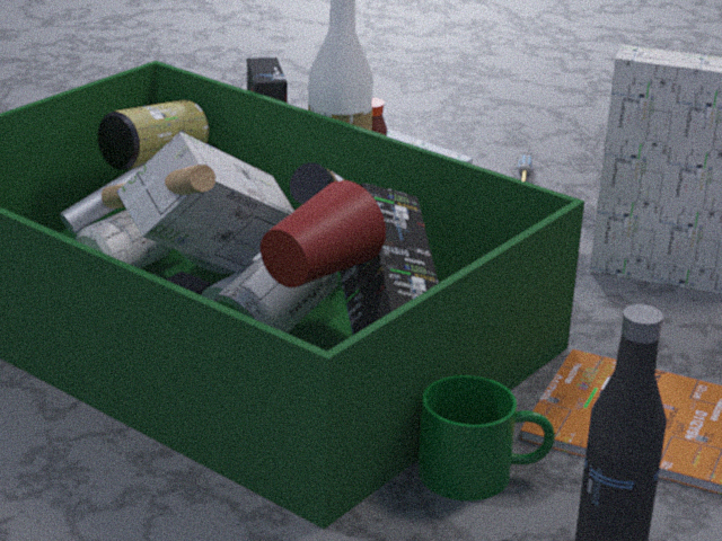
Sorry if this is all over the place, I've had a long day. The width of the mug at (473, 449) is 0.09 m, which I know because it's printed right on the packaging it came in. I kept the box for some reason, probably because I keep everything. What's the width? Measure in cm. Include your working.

Actual size ~ 9.0 cm (from the question)
Answer: 9.0 cm
